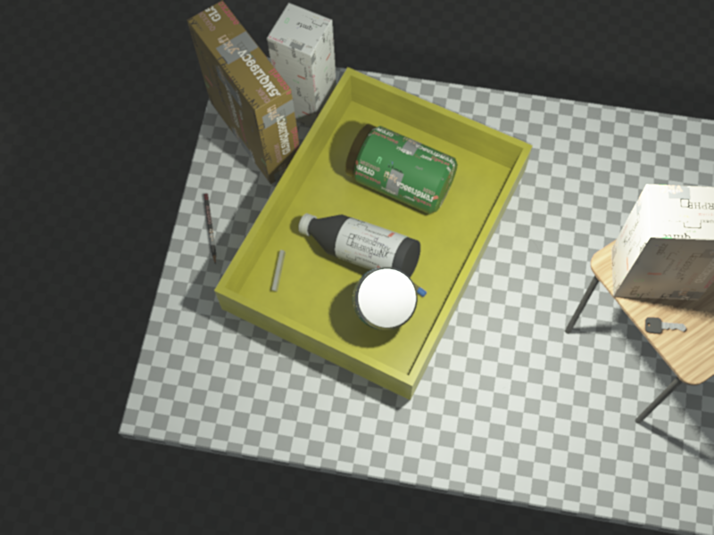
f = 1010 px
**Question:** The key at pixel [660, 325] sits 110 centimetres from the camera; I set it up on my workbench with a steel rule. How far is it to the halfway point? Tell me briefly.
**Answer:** Going by the figure you gave, it's 55 centimetres.

